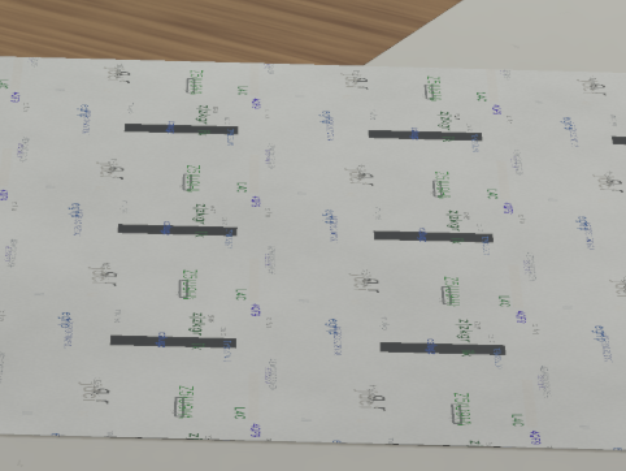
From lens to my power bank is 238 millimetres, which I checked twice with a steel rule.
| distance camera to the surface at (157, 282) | 1053 millimetres |
